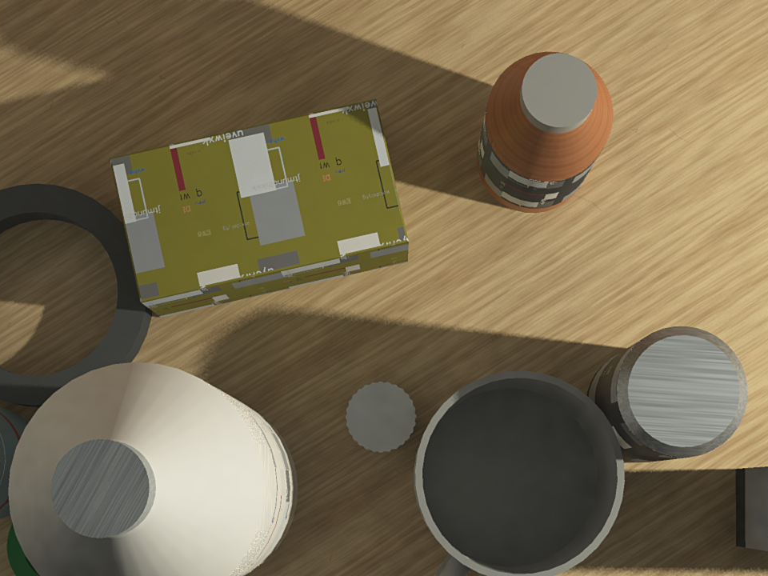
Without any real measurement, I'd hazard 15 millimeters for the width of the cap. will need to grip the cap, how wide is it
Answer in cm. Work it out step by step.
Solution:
Depth ≈ 87.3 cm
Opposite edges: (347, 420), (414, 413)
Apparent size = √((414 - 347)² + (420 - 413)²) = 67 px
Focal length ≈ 1890 px
Physical size = depth · apparent size / focal length = 87.3 · 67 / 1890 = 3.1 cm
